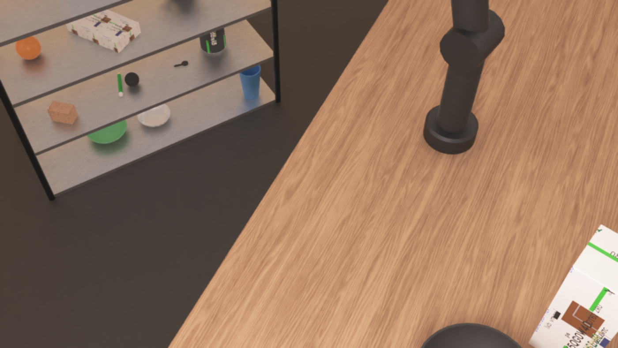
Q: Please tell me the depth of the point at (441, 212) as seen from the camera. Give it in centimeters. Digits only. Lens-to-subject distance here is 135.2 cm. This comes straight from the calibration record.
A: 135.2
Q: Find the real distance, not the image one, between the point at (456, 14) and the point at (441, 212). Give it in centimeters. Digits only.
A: 37.1
